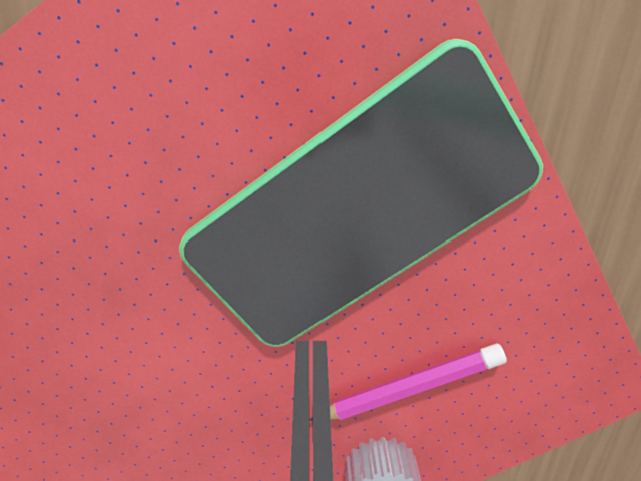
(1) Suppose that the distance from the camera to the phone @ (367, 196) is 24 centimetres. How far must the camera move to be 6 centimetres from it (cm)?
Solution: 18 centimetres
